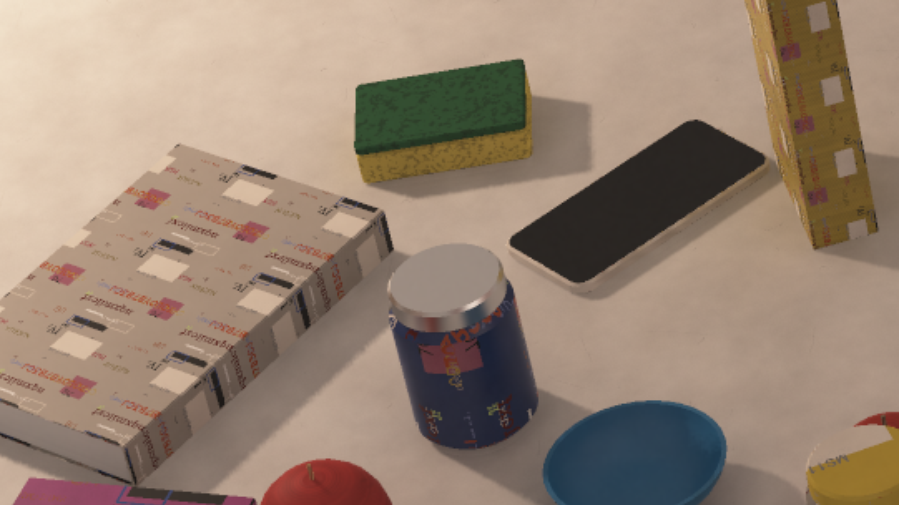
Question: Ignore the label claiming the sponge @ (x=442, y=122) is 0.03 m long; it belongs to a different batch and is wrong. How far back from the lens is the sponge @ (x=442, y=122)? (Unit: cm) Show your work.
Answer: True span ≈ 11.2 cm
Endpoints: (354, 135), (531, 107)
Span in pixels = √((531 - 354)² + (135 - 107)²) = 179 px
Focal length ≈ 5400 px
Depth = focal length × true span / span in pixels = 5400 × 11.2 / 179 = 337.9 cm
